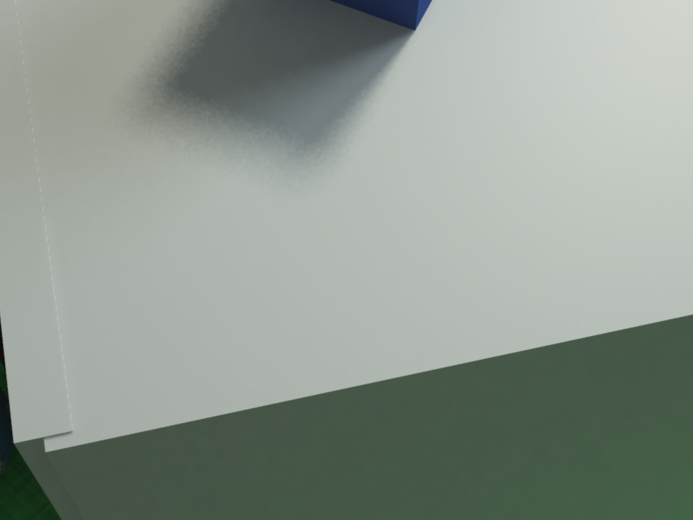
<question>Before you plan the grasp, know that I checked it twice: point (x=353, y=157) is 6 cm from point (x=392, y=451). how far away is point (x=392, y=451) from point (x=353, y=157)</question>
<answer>It comes to 6 cm.</answer>
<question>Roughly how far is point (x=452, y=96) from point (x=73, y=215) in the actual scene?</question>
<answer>It comes to 8 cm.</answer>
